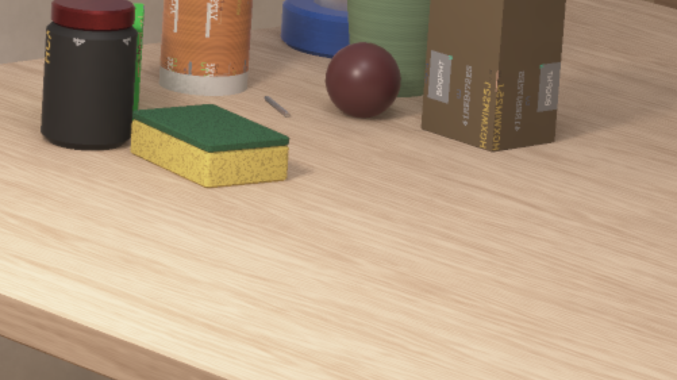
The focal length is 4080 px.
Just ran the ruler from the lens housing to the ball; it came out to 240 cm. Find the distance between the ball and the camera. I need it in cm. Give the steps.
Depth ≈ 240.0 cm (given)
No estimate is needed, so the answer is 240.0 cm.
